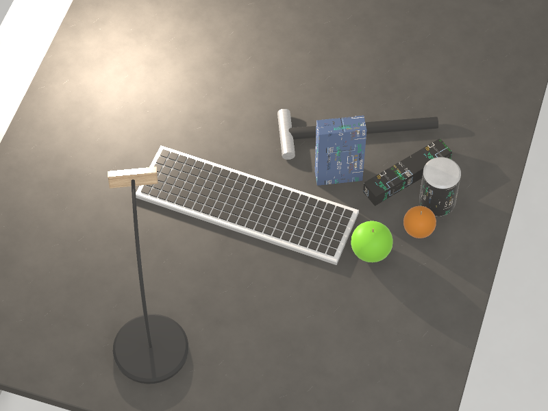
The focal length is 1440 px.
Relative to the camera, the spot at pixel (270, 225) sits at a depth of 9 ft.
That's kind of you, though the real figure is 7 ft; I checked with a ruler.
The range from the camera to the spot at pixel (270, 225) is 7 ft.
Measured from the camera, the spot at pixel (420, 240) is 7 ft away.
